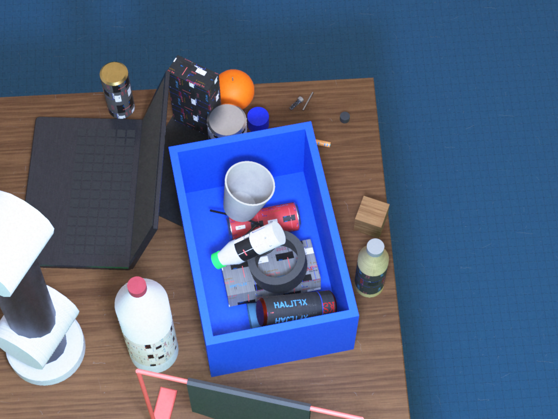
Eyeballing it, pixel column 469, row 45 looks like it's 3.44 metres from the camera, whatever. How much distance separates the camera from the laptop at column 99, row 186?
Around 2.41 metres.
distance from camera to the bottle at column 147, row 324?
2.06 metres from the camera.
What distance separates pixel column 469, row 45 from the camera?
I'd say 3.48 metres.
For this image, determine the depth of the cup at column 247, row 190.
2.31 metres.
